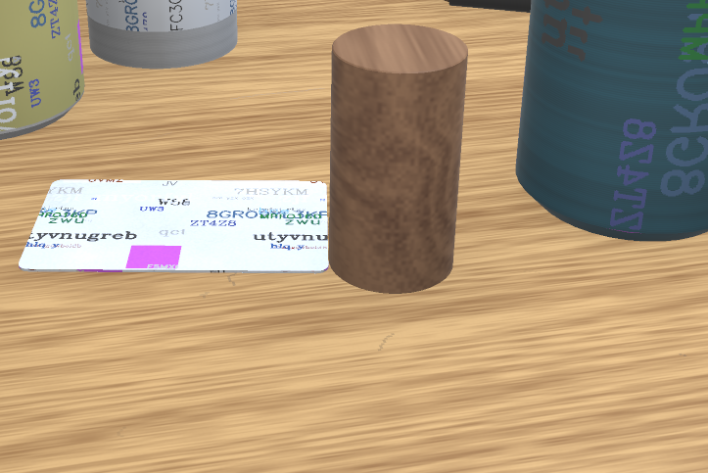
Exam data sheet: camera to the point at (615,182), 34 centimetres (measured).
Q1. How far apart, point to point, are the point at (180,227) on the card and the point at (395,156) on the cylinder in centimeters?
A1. 8 centimetres

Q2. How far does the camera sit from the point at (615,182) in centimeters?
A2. You said it's 34 centimetres.

